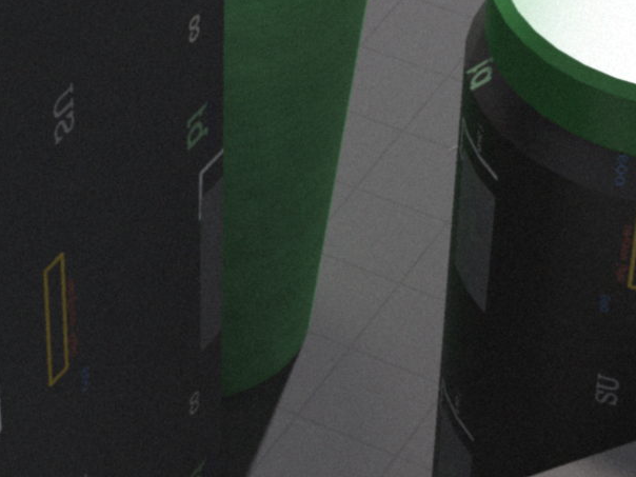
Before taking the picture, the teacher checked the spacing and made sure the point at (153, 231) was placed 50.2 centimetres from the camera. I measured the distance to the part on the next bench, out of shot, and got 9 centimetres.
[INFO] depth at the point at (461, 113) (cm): 50.7
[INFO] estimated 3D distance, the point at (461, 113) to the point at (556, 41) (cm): 3.7
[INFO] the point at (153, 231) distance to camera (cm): 50.2
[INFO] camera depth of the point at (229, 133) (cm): 54.6
